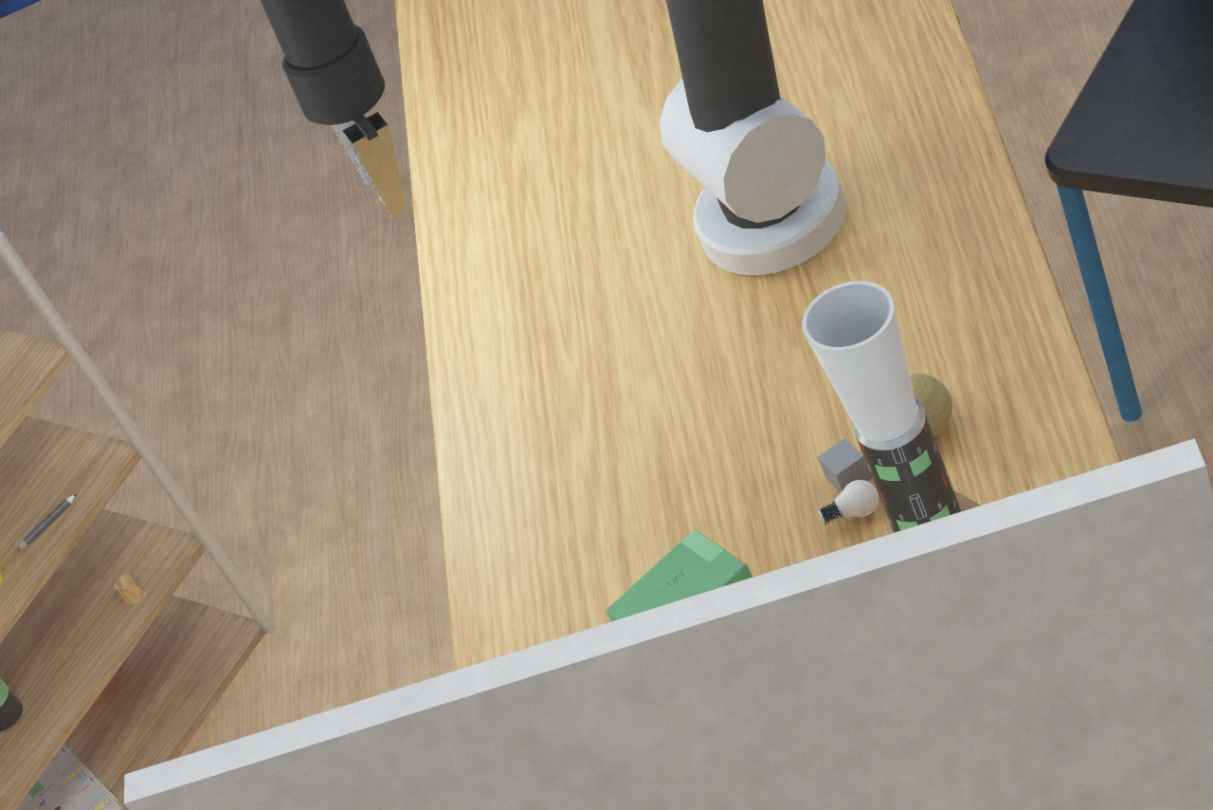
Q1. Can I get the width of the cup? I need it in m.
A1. 0.06 m.

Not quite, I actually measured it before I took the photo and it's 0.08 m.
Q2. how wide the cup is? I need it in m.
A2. 0.08 m.

